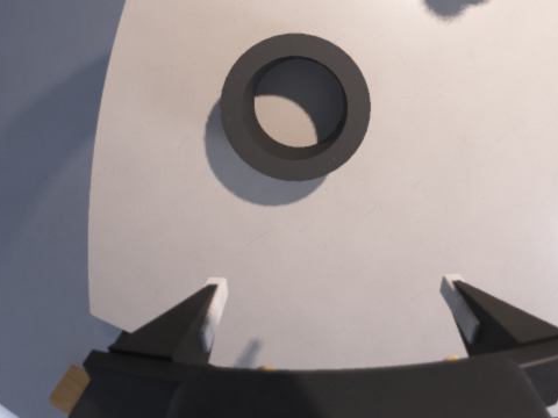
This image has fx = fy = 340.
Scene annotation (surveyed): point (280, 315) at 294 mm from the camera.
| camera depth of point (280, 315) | 294 mm |
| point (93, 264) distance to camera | 301 mm |
